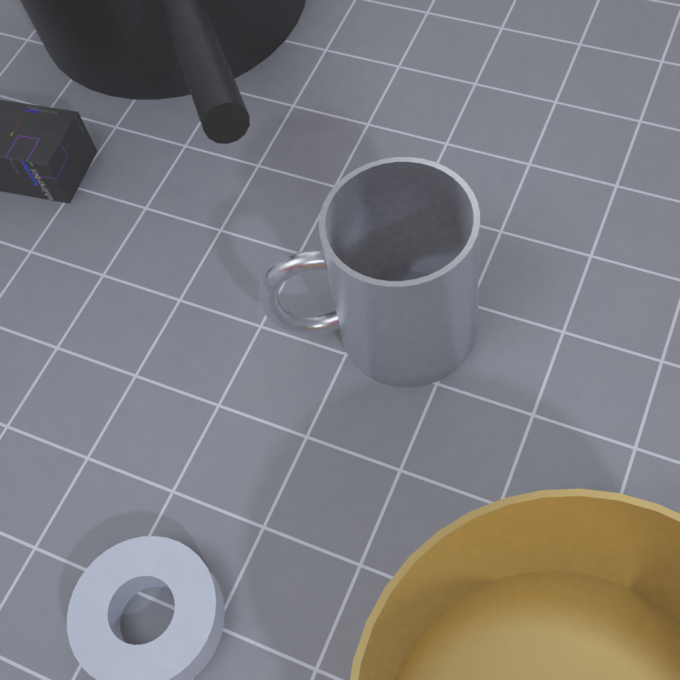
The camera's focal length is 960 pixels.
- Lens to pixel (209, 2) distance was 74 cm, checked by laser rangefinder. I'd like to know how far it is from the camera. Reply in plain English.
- No need to estimate: it's 74 cm.
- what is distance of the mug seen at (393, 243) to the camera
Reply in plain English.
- The depth is 66 cm.
